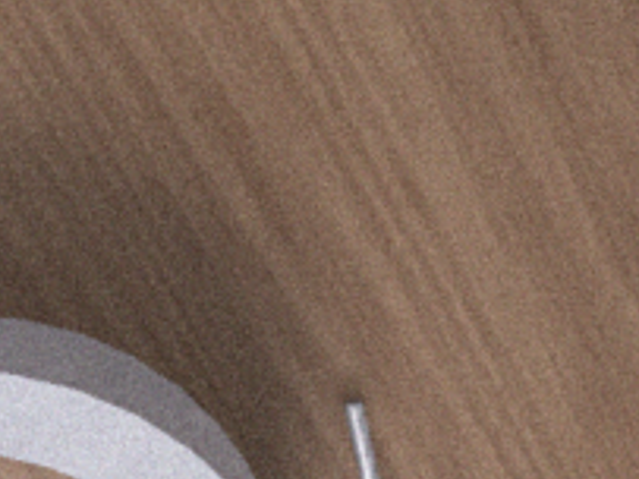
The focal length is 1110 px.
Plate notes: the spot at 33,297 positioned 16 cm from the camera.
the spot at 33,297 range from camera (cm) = 16
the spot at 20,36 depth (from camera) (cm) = 15.2
